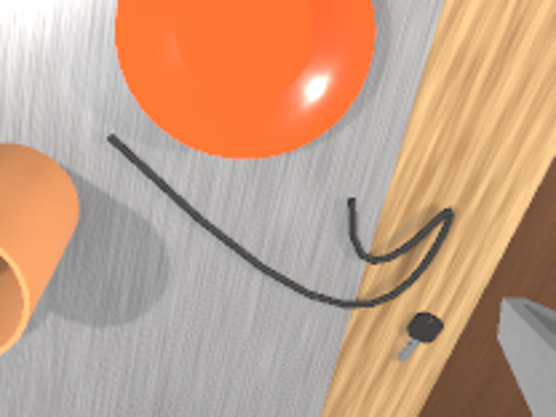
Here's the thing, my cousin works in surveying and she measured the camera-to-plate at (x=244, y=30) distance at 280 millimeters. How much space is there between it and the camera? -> 280 millimeters
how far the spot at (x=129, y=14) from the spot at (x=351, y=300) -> 179 millimeters
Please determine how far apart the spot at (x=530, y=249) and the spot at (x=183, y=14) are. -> 792 millimeters
